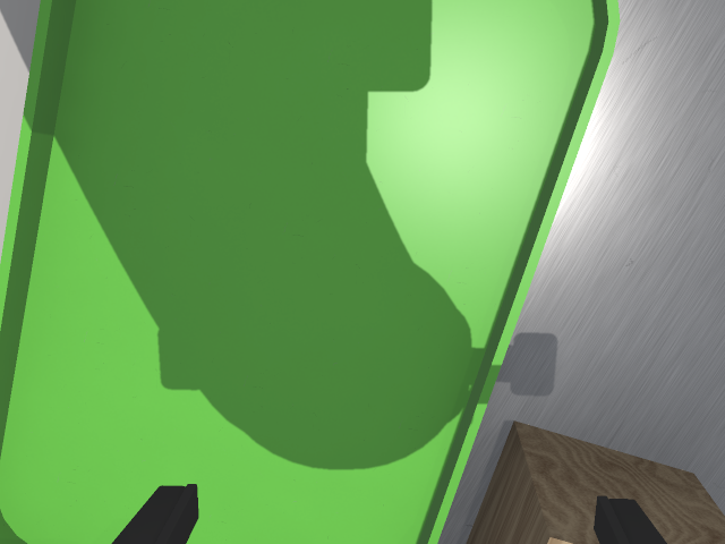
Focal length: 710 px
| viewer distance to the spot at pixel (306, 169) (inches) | 8 |
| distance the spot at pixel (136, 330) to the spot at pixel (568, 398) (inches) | 5 |
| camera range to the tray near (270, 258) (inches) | 8 |
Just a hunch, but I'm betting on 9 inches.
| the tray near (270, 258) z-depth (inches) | 8 |
